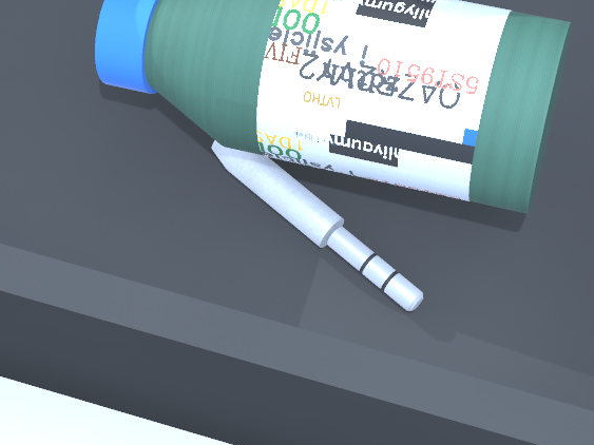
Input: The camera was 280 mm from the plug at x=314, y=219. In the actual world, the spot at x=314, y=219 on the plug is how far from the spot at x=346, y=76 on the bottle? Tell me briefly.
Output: Straight line: 37 mm.
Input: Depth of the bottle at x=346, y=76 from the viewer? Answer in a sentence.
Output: That's 256 mm.
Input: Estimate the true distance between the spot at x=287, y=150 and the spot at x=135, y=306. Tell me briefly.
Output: Straight line: 60 mm.
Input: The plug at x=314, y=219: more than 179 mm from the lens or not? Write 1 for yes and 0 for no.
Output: 1
